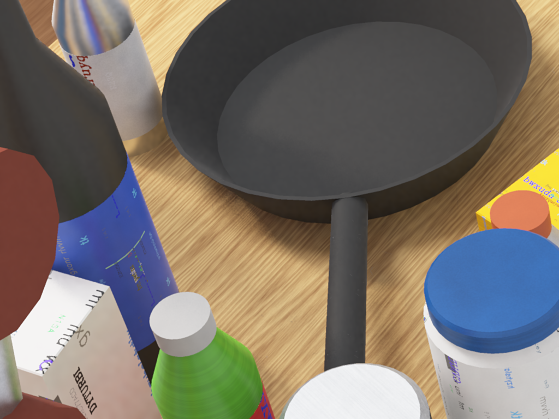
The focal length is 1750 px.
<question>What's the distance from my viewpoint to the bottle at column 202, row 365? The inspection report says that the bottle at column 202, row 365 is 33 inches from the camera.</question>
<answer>33 inches</answer>
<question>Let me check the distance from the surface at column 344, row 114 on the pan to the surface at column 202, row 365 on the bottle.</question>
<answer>13.3 inches</answer>
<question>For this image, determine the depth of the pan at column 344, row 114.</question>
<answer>44.8 inches</answer>
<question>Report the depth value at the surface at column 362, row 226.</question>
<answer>39.6 inches</answer>
